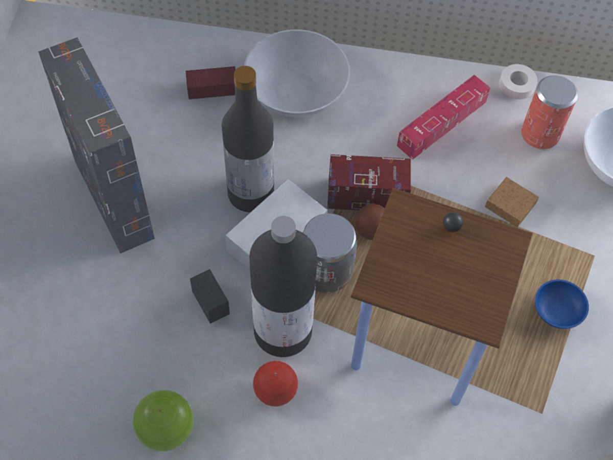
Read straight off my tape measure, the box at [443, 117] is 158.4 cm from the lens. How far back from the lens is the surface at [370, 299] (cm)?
That's 117.9 cm.
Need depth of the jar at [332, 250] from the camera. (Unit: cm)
It's 137.6 cm away.
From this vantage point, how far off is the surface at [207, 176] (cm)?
156.6 cm.
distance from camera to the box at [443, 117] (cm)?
158.4 cm, going by the figure you gave.
